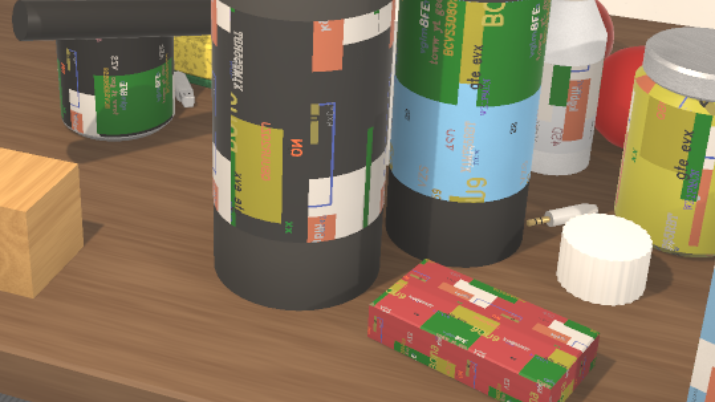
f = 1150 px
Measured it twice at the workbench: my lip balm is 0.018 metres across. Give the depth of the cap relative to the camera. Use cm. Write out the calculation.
True size ≈ 4.3 cm
Opposite edges: (560, 253), (648, 265)
Apparent size = √((648 − 560)² + (265 − 253)²) = 89 px
Depth = focal length × true size / apparent size = 1150 × 4.3 / 89 = 55.6 cm
